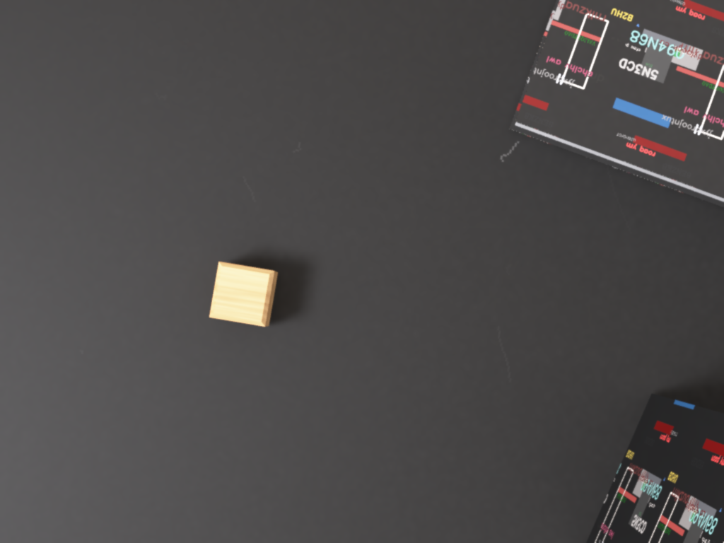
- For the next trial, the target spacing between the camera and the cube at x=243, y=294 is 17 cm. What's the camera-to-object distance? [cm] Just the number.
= 42.4
